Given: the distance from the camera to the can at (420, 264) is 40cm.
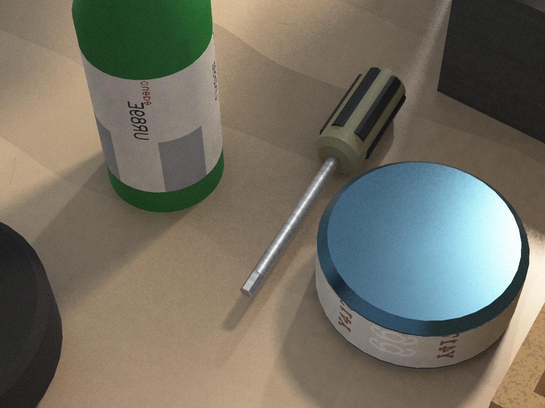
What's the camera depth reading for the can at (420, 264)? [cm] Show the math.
Depth ≈ 40.0 cm (your figure)
So the depth is 40.0 cm.
